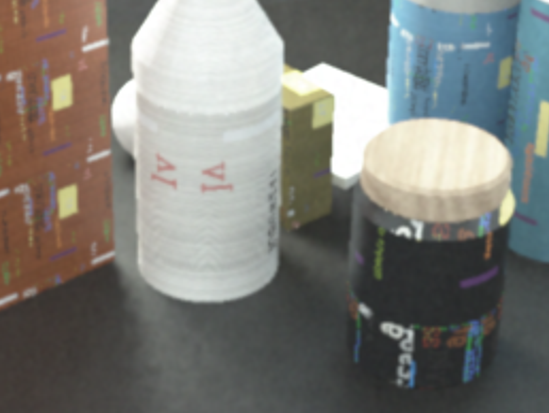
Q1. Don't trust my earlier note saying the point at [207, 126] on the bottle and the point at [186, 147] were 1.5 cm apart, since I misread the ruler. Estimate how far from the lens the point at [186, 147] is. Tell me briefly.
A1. 66 cm from the camera.

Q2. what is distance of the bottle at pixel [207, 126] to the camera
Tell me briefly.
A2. That's 65.3 cm.

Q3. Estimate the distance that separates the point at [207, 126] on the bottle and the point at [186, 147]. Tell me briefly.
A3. I get 1.4 cm.

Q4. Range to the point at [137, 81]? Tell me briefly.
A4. Maybe 66.5 cm.

